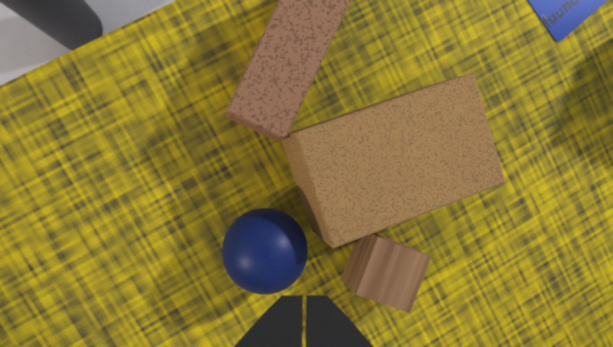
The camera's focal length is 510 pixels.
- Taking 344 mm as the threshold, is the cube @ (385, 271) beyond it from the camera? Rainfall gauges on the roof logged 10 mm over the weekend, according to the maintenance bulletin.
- No.
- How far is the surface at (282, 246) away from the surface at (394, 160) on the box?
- Approximately 61 mm.
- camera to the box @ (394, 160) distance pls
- I'd estimate 217 mm.
